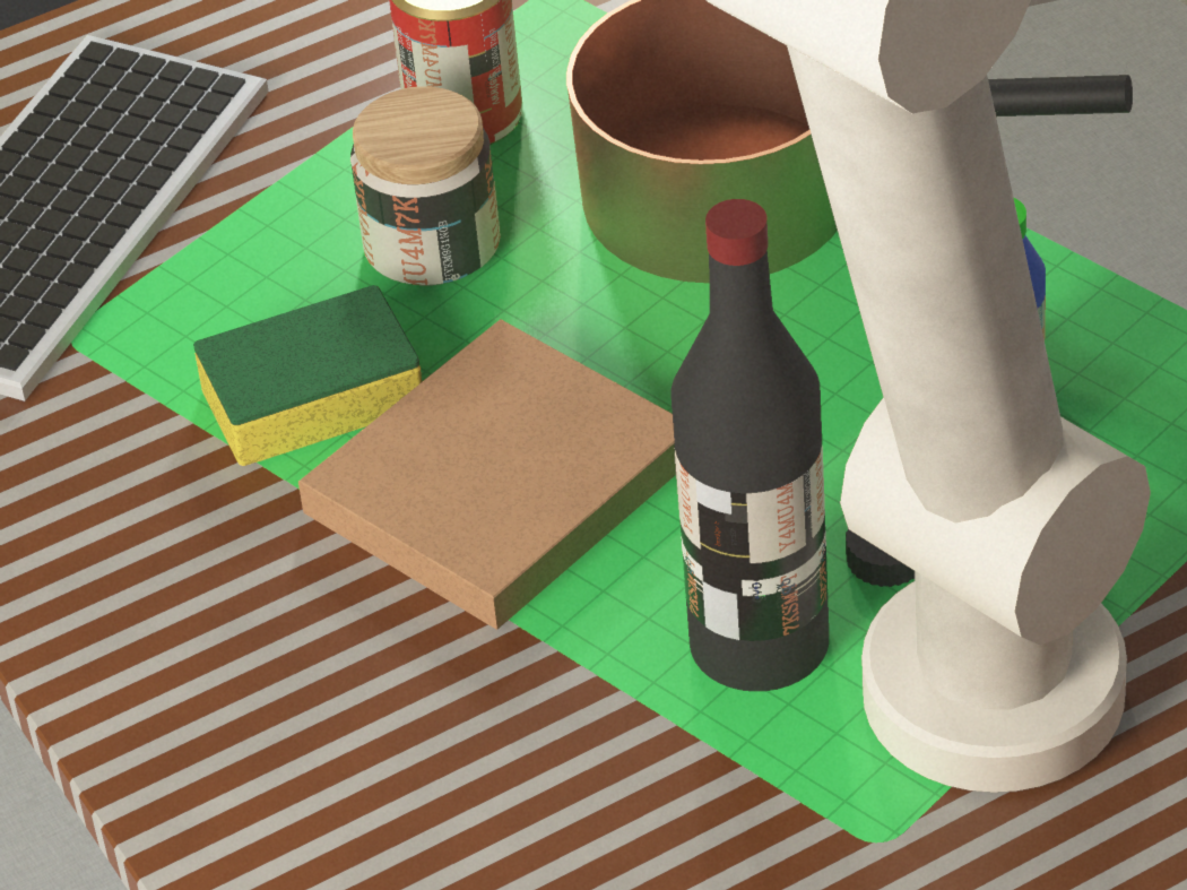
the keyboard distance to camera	7.7 ft
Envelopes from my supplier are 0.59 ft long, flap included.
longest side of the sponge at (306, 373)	0.4 ft
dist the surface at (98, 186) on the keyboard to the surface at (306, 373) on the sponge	0.8 ft
